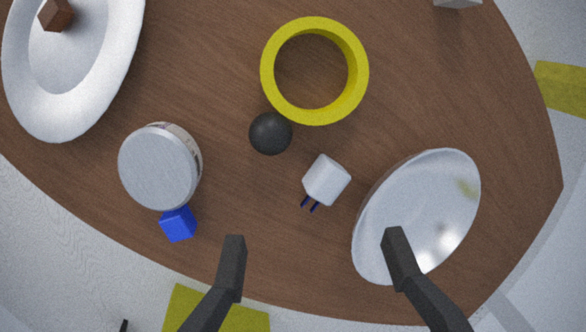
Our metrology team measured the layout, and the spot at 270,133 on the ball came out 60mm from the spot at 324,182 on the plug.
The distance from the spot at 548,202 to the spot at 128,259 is 1701mm.
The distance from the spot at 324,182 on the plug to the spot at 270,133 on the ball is 60mm.
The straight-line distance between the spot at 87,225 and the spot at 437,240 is 1422mm.
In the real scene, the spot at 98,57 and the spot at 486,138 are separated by 454mm, point to point.
